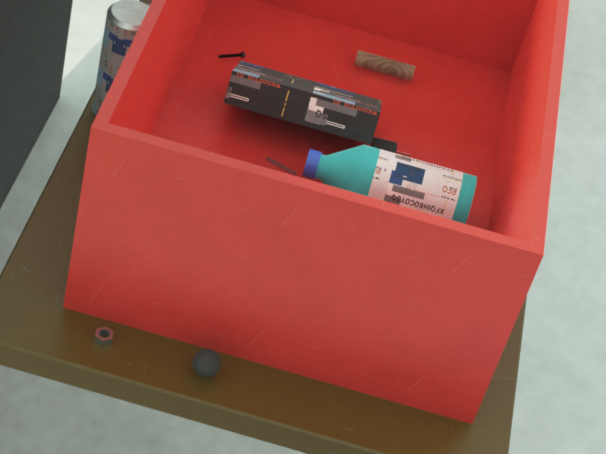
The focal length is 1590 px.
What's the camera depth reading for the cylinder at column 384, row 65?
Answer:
1.87 meters
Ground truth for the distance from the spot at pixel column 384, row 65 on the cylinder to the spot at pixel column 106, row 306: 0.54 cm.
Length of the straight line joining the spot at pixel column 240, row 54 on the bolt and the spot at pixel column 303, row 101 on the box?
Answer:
0.17 meters
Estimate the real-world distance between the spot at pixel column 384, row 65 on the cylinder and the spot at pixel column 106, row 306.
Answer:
I think there's been a mix-up: it looks like 0.54 meters, not 0.54 cm.
